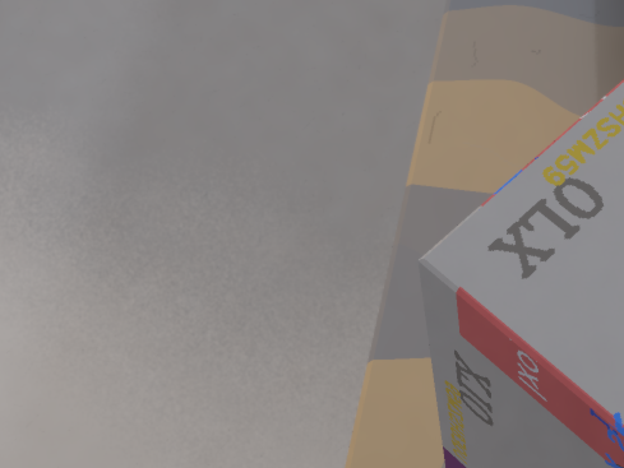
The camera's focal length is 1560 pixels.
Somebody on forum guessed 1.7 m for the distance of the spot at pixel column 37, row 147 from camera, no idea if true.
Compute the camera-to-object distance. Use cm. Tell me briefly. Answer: 144.5cm or so.
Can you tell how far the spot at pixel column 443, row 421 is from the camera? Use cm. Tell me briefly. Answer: 33.4cm, roughly.
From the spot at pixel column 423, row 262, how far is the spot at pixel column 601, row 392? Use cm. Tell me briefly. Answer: Roughly 4cm.
